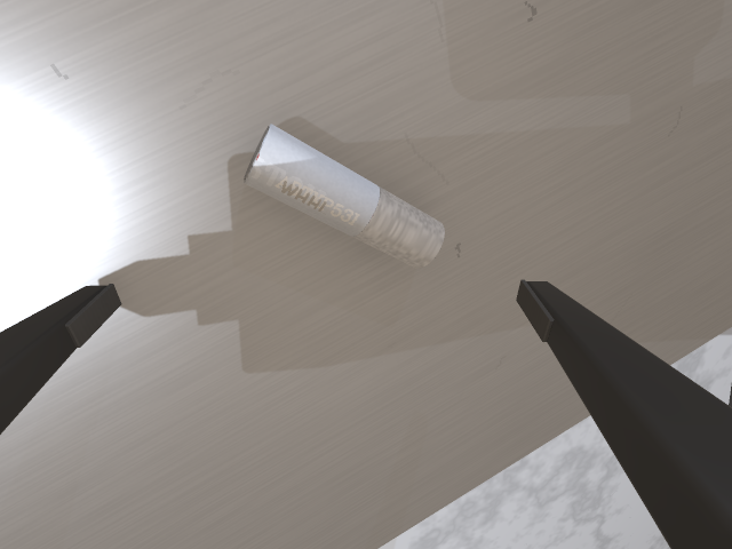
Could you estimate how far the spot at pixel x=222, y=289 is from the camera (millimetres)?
98 millimetres
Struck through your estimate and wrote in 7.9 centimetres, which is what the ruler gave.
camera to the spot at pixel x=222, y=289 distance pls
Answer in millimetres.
79 millimetres
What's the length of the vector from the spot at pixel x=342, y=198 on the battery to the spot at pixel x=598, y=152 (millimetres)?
71 millimetres
